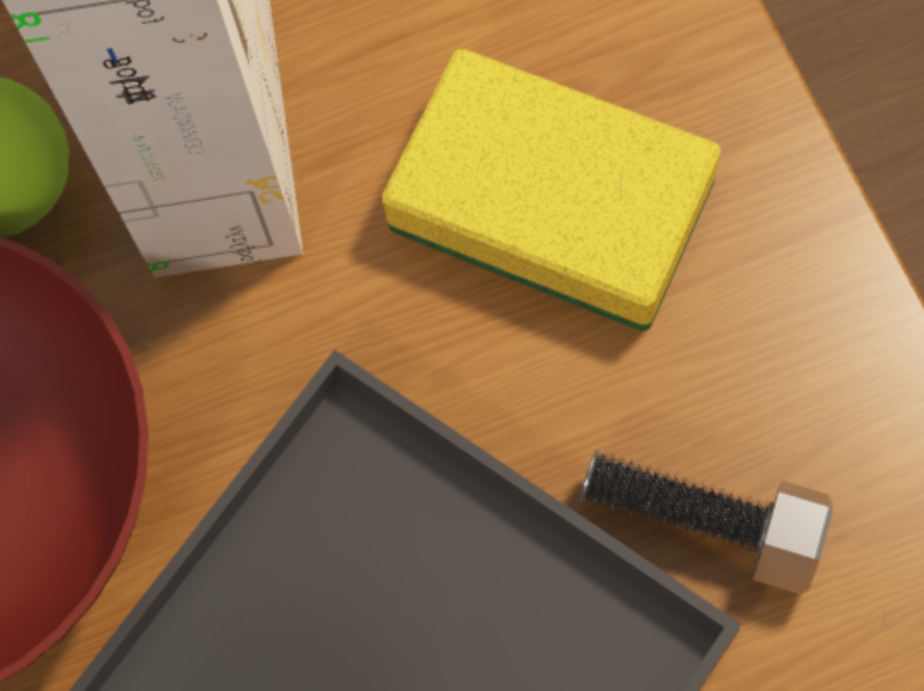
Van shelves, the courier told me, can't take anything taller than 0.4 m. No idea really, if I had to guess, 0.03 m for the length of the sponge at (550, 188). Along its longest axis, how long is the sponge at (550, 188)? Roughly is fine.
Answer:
About 0.11 m
